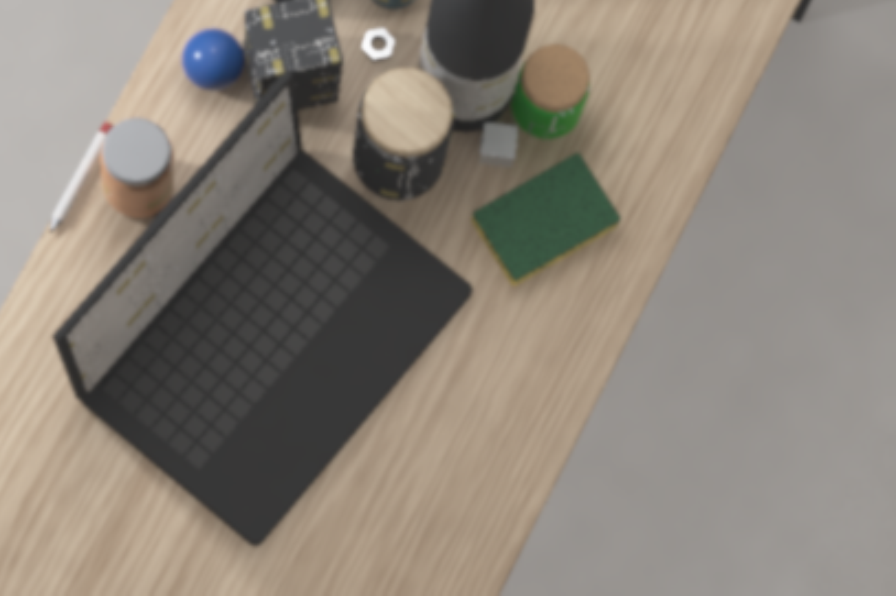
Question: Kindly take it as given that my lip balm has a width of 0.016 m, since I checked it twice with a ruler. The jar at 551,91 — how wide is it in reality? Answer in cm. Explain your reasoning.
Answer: Distance ≈ 316.2 cm
Edges: (518, 81), (583, 102)
Size in the image = √((583 − 518)² + (102 − 81)²) = 68 px
Focal length ≈ 3610 px
Physical size = distance × size in the image / focal length = 316.2 × 68 / 3610 = 6.0 cm
